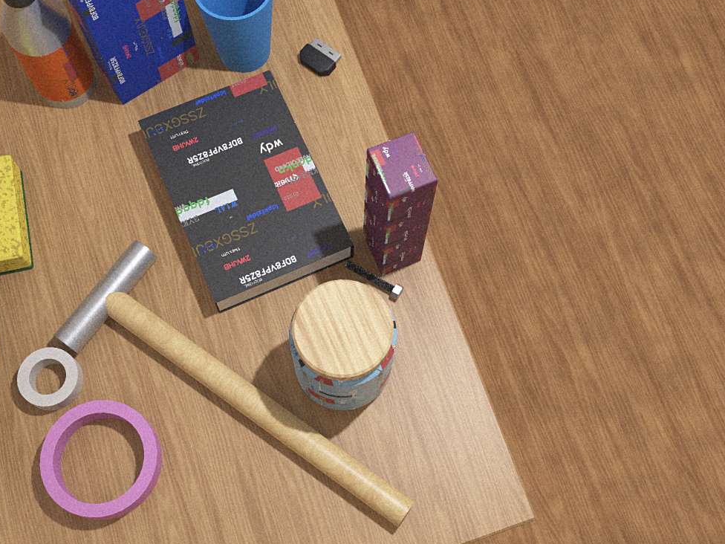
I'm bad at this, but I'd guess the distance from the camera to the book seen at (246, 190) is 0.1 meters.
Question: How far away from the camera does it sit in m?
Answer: About 0.891 meters

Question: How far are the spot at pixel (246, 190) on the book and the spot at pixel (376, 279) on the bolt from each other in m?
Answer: About 0.143 meters

